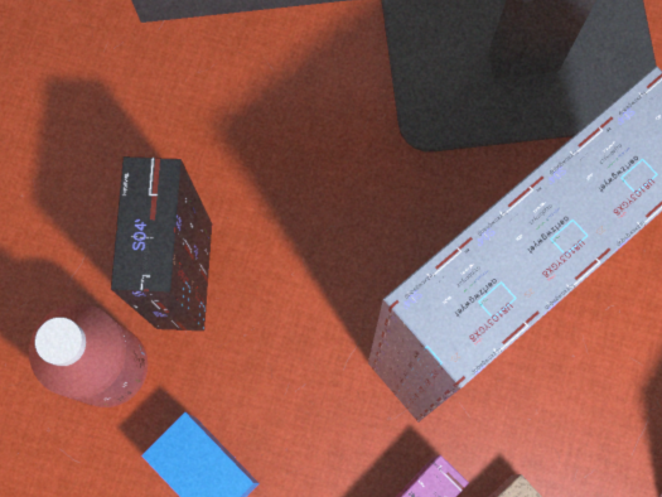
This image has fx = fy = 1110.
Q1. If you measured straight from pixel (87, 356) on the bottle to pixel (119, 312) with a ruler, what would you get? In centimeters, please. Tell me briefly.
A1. Roughly 14.3cm.

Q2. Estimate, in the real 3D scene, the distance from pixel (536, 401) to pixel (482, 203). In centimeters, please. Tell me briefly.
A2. 16.3cm or so.

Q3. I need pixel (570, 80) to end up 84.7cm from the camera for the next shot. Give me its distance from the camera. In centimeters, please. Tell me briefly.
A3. Depth: 91.3cm.

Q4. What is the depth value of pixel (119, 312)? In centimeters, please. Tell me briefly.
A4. About 88.6cm.

